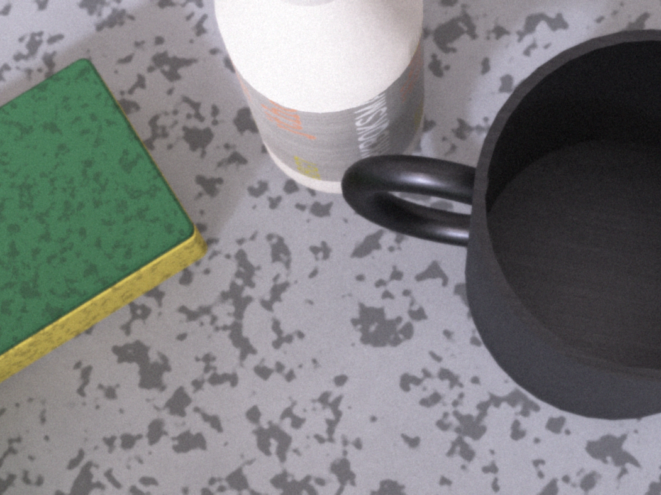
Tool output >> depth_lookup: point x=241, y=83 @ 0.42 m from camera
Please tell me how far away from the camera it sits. 0.42 m
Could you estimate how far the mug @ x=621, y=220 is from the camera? 0.475 m
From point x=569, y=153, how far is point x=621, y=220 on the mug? 0.027 m
